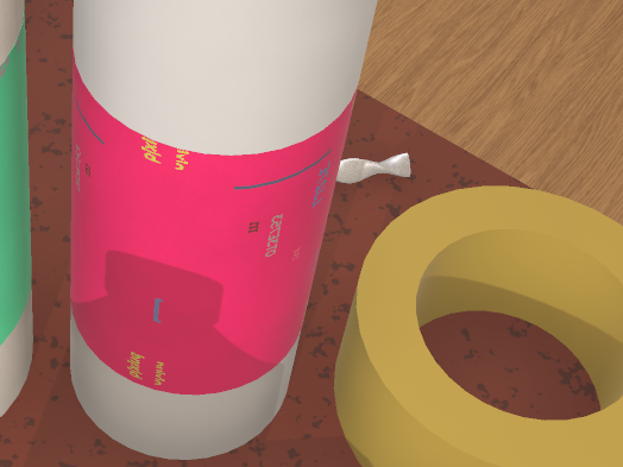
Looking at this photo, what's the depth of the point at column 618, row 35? About 179.6 cm
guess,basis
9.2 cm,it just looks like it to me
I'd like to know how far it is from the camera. About 179.6 cm
